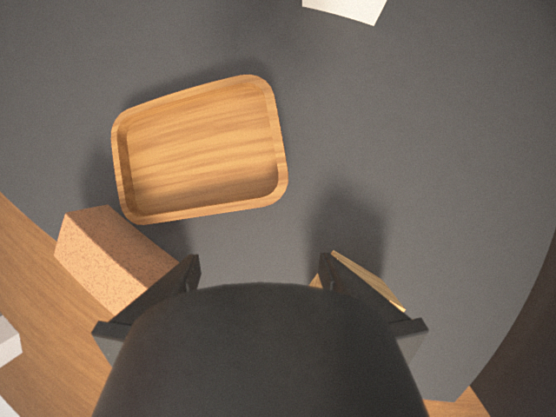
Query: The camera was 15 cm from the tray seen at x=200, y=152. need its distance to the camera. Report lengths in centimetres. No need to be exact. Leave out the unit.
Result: 15
